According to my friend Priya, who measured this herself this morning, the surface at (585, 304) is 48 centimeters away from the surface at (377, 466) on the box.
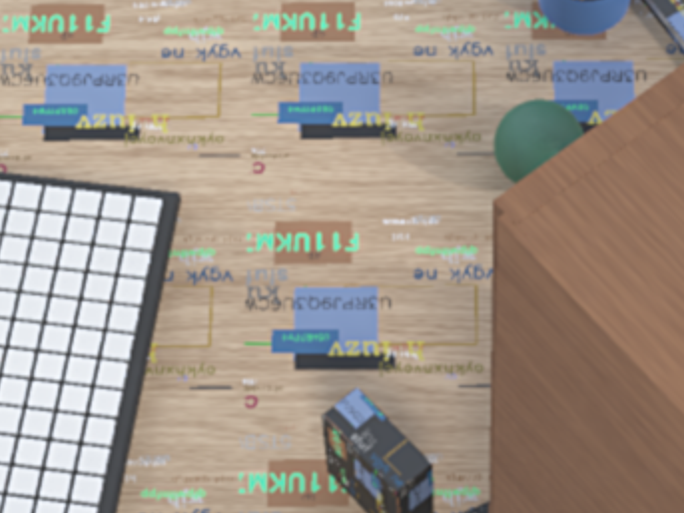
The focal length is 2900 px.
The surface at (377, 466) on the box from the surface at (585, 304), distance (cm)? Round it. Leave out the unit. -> 48
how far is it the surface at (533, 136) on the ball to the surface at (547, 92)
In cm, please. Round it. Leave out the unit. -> 8
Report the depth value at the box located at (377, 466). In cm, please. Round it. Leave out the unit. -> 154
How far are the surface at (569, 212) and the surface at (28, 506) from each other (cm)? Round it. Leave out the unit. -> 59
